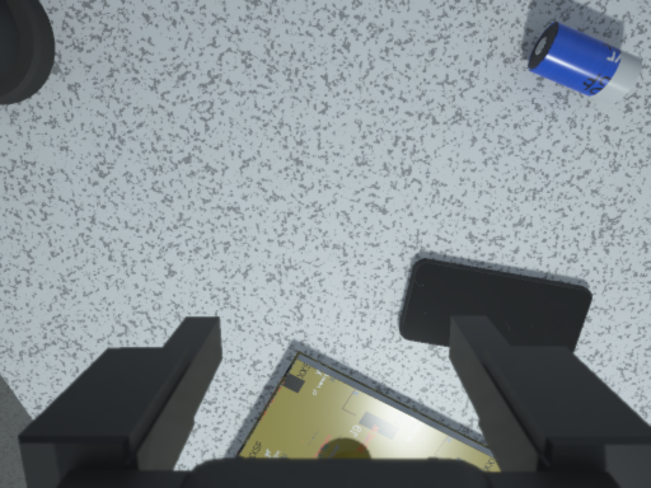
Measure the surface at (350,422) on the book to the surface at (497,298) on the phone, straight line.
158 mm
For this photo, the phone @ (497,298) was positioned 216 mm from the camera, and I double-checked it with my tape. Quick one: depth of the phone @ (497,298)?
216 mm
